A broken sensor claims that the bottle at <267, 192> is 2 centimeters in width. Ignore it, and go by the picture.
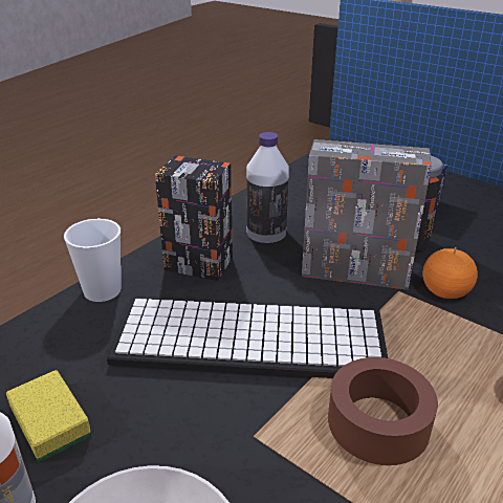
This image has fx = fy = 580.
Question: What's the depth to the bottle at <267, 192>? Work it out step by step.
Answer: Actual size ≈ 6.5 cm
Opposite edges: (247, 187), (287, 187)
Size in pixels = 287 − 247 = 40 px
Distance from the camera = focal length × actual size / size in pixels = 580 × 6.5 / 40 = 94.2 cm
